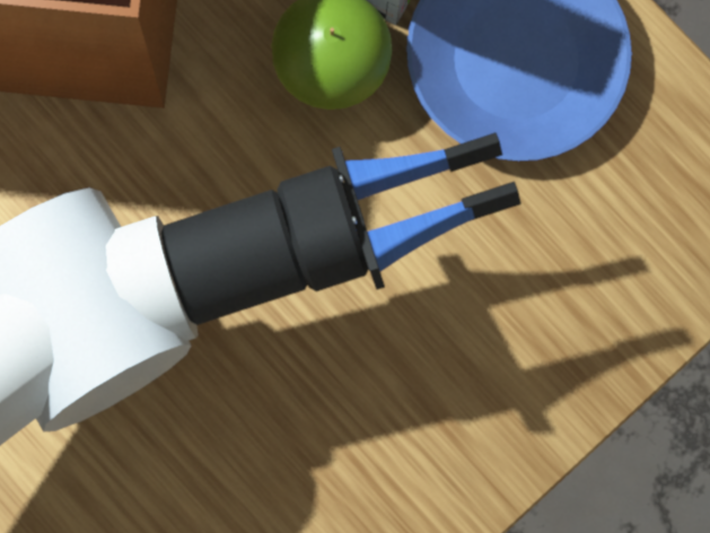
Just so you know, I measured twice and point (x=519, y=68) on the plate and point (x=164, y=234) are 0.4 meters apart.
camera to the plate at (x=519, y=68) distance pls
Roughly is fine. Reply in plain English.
The depth at the plate at (x=519, y=68) is 1.9 meters.

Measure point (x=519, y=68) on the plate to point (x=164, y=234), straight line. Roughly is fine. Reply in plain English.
The direct distance between point (x=519, y=68) on the plate and point (x=164, y=234) works out to 0.4 meters.

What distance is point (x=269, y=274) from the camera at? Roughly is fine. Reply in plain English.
The range from the camera to point (x=269, y=274) is 1.7 meters.

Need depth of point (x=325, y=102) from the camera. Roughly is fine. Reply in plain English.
The z-distance from the camera to point (x=325, y=102) is 1.8 meters.

